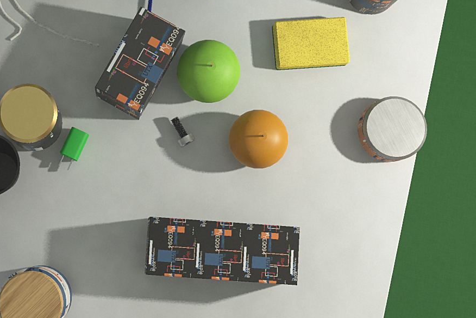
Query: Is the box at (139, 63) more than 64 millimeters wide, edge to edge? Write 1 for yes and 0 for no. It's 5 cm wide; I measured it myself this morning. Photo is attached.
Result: 0
